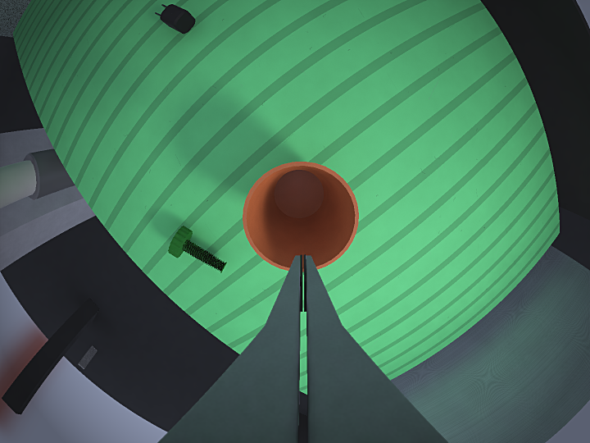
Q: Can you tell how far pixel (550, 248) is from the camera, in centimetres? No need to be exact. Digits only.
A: 33
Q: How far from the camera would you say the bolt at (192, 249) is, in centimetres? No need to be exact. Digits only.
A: 26
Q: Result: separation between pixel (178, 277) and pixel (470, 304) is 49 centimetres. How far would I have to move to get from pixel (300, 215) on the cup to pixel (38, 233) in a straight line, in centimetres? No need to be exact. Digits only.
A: 117
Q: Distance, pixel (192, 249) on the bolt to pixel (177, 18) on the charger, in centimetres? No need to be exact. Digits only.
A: 26
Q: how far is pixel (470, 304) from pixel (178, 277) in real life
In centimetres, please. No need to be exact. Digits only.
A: 49
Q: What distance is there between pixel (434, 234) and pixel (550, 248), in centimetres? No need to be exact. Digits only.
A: 47
